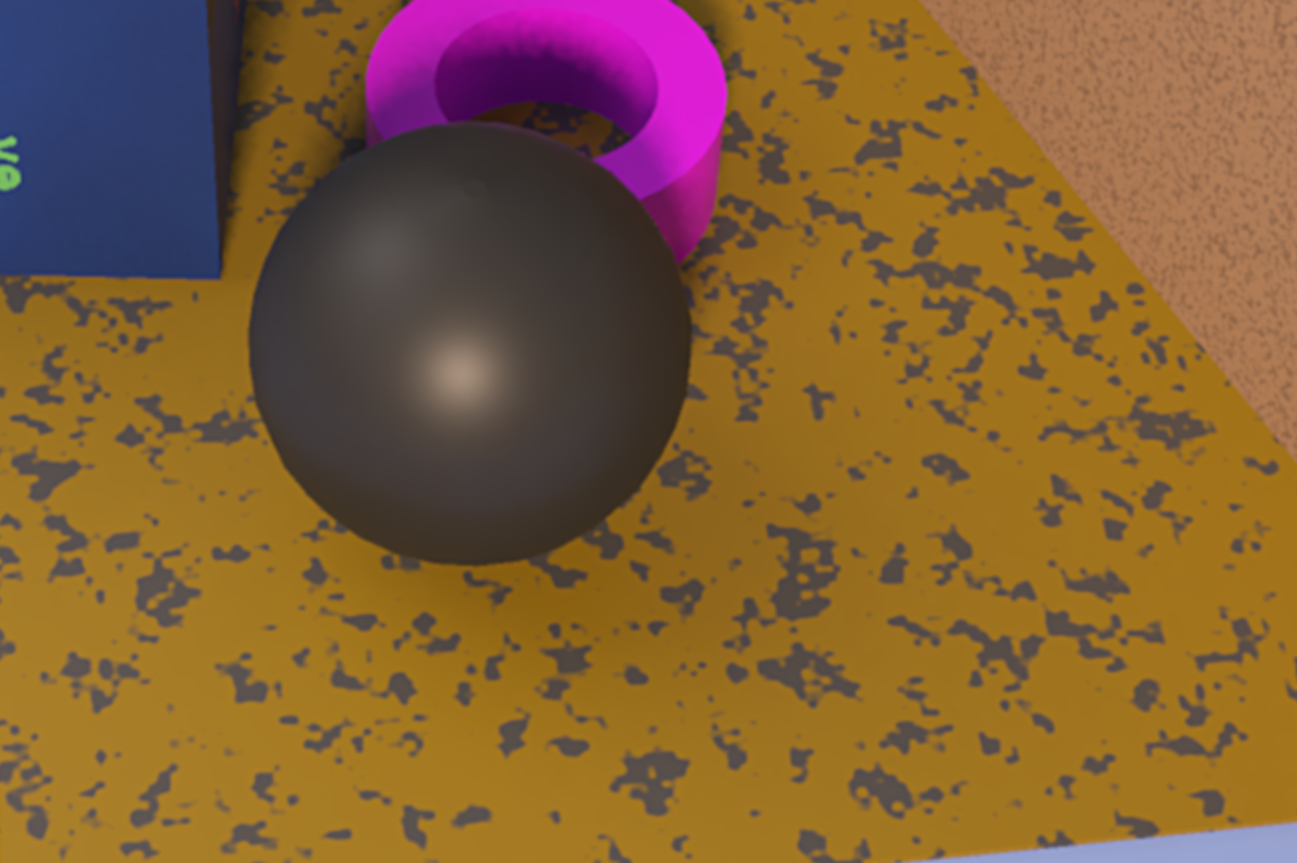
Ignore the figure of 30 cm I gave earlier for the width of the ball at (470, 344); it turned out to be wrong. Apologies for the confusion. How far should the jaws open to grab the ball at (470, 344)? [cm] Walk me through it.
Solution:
Distance ≈ 41.6 cm
Edges: (272, 437), (672, 250)
Size in the image = √((672 - 272)² + (437 - 250)²) = 442 px
Focal length ≈ 3340 px
Real size = distance · size in the image / focal length = 41.6 · 442 / 3340 = 5.5 cm
